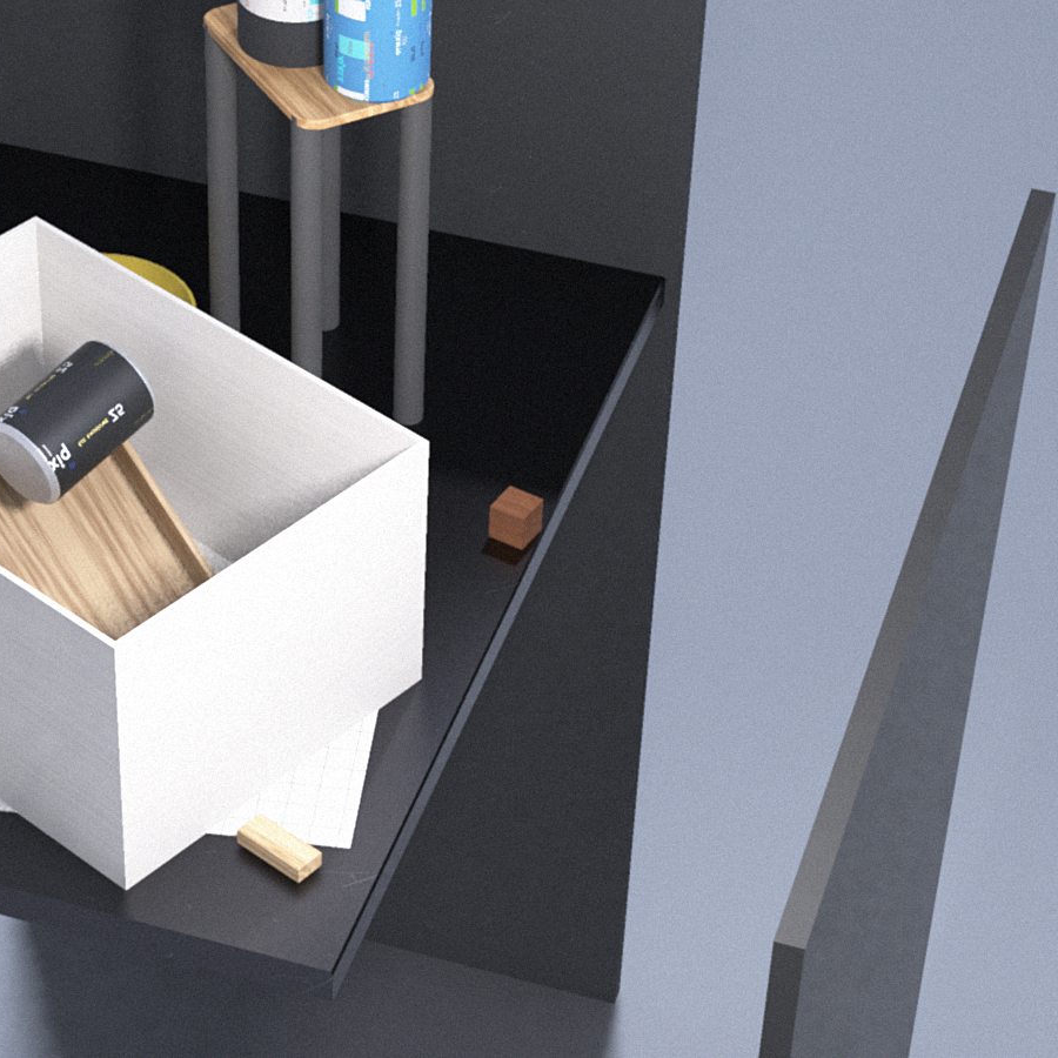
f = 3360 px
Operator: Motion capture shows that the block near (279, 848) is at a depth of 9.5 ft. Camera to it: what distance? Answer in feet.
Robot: 9.5 ft.
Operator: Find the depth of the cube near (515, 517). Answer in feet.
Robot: About 10.6 ft.
